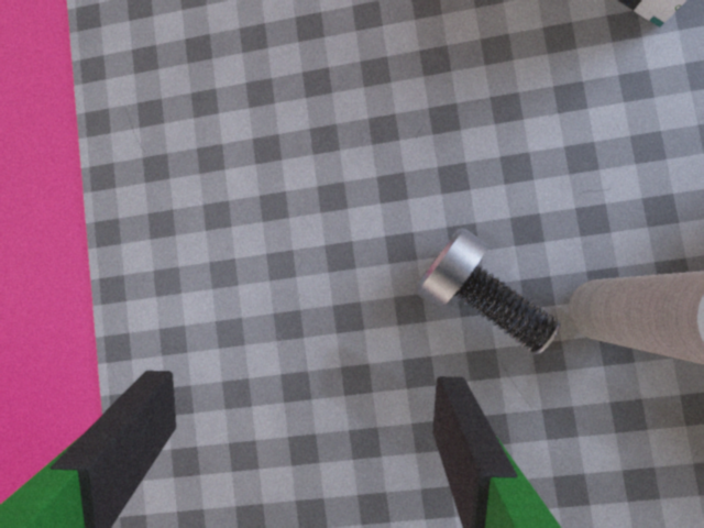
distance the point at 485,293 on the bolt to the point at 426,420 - 5.9cm
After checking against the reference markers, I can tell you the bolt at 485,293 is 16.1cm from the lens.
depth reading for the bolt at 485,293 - 16.1cm
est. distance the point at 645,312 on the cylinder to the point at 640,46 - 12.3cm
